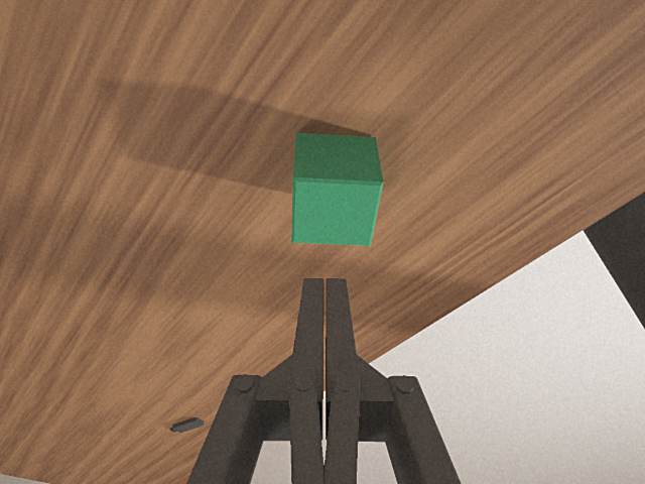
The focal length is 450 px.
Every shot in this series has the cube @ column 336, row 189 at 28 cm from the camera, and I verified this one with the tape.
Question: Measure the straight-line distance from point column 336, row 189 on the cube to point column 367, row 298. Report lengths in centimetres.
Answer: 19.3 cm

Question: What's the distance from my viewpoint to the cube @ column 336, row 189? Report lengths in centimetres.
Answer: 28 cm

